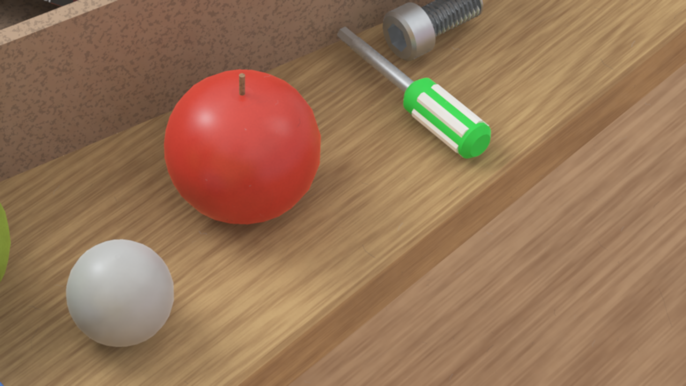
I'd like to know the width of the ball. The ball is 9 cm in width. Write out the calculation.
Actual size = 9.0 cm (from the question)
So the width is 9.0 cm.
